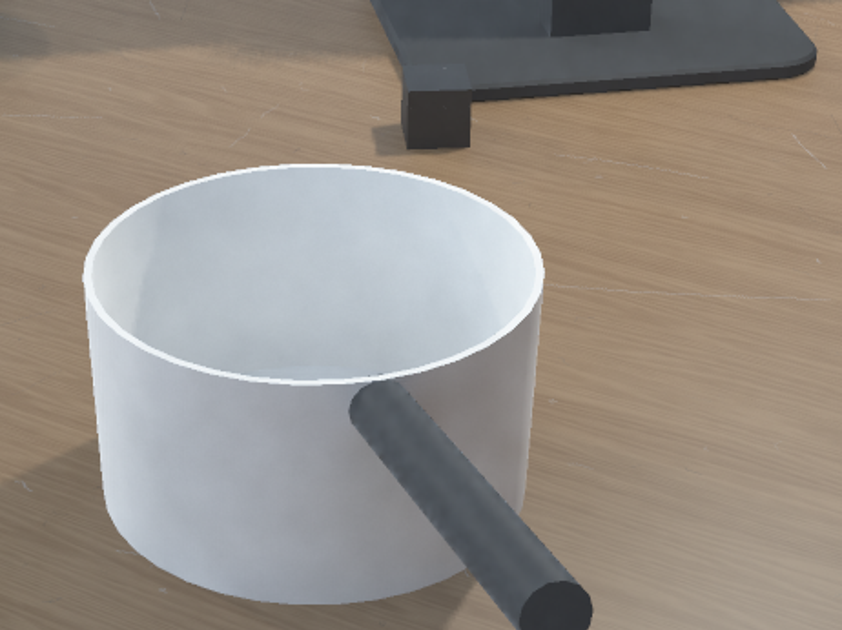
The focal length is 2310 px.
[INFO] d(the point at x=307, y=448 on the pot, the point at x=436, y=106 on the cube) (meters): 0.387
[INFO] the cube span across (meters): 0.034
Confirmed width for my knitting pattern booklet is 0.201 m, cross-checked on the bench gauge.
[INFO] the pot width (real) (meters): 0.162
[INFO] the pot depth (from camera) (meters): 0.798
